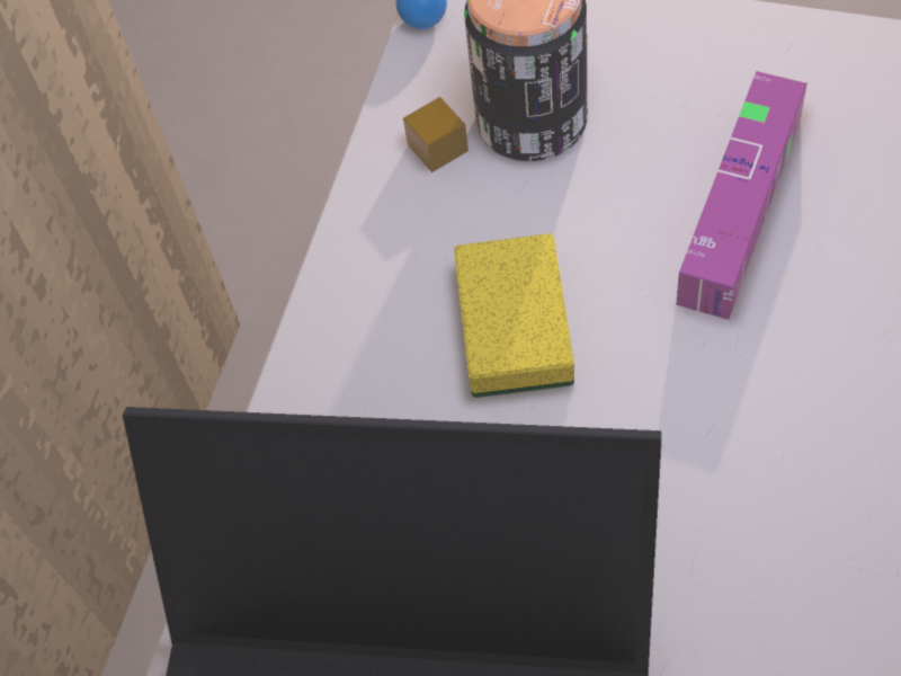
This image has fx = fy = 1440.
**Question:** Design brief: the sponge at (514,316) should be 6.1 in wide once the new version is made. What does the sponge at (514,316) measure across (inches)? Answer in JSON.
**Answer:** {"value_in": 2.8}

